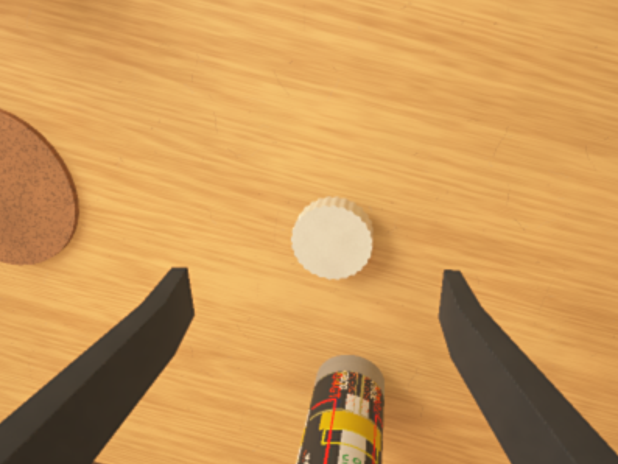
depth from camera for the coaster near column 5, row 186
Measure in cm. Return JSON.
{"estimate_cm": 28}
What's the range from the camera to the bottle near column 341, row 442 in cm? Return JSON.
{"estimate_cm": 23}
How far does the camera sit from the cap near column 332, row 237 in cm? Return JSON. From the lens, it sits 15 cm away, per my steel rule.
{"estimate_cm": 15}
